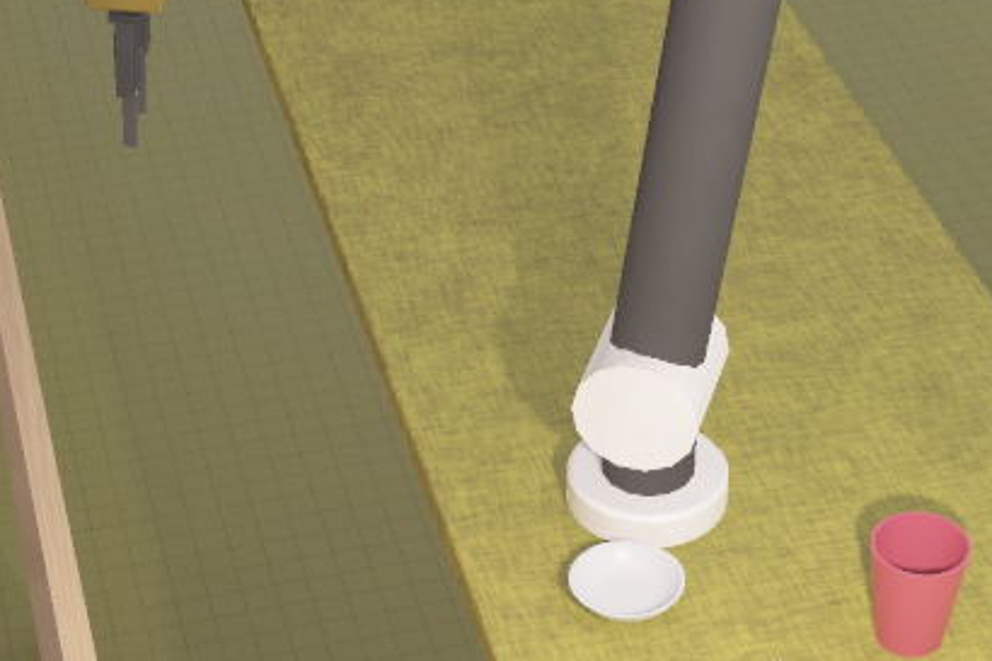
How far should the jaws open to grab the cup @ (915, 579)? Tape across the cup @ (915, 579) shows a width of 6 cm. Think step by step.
Real span = 6.0 cm (from the question)
Answer: 6.0 cm
